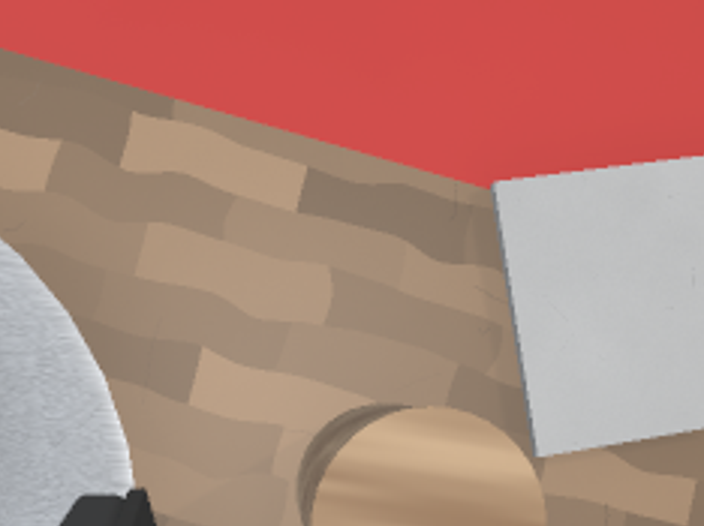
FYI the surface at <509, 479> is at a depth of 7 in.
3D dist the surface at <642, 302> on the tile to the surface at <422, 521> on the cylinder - 4 in
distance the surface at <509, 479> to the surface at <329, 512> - 1 in
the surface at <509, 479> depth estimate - 7 in
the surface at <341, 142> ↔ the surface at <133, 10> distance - 2 in
